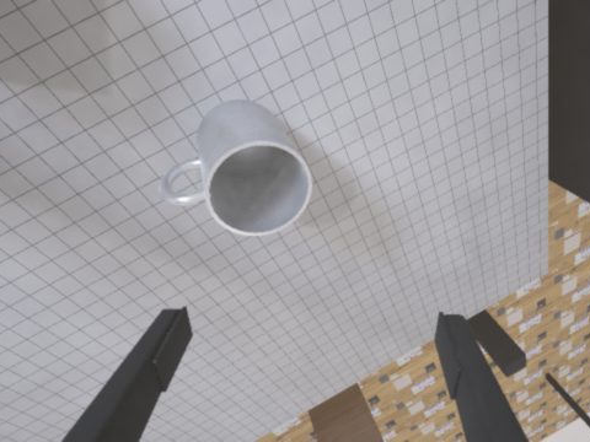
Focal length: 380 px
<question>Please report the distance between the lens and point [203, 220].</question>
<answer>approx. 16.9 inches</answer>
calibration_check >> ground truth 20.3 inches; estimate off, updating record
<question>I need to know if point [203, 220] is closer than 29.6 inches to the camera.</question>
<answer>yes</answer>
